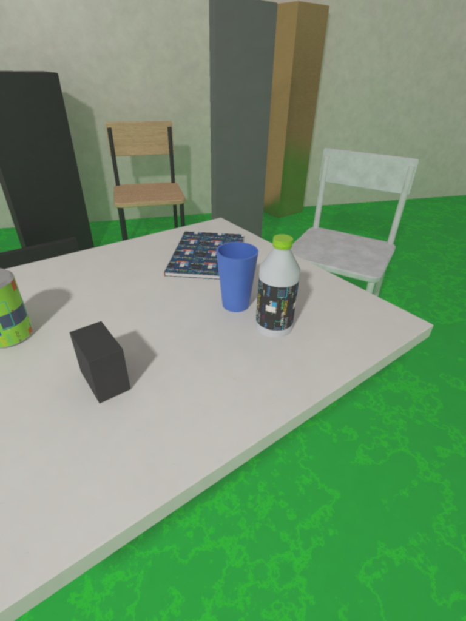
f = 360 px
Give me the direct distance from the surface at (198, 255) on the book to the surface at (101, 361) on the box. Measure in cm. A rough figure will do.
approx 45 centimeters

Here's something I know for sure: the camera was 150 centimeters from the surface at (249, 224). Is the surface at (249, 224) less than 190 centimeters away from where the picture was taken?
Yep

